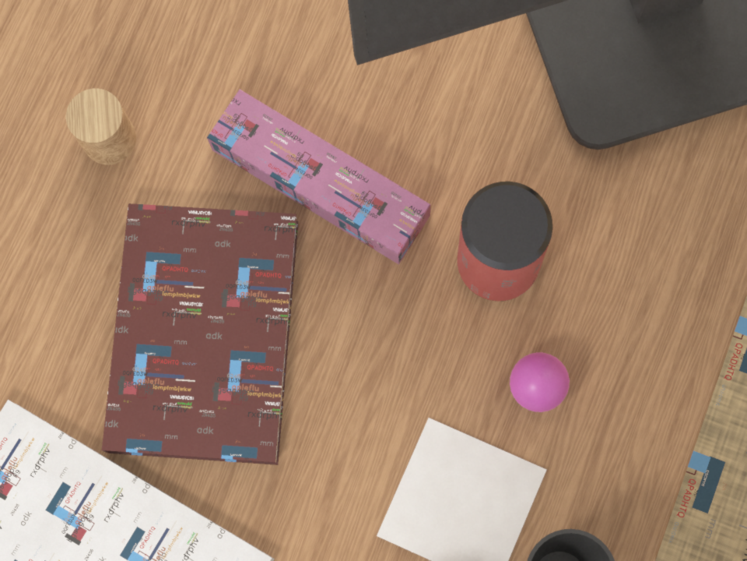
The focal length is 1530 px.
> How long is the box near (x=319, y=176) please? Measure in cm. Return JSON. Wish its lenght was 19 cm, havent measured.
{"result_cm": 18.2}
